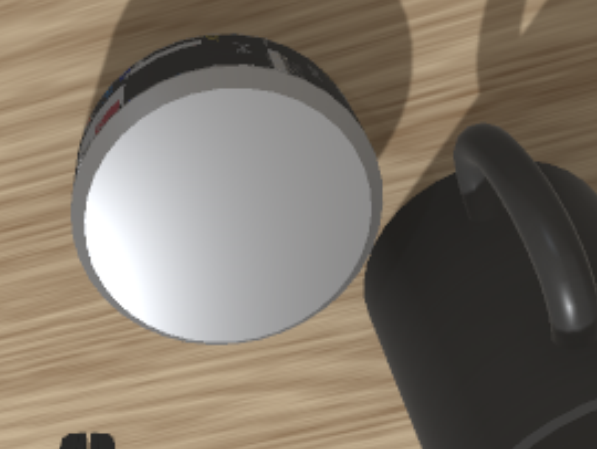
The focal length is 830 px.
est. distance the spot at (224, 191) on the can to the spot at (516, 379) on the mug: 84 mm
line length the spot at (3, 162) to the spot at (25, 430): 109 mm
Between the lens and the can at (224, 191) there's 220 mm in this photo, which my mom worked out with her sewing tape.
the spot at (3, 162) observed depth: 242 mm
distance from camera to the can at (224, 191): 220 mm
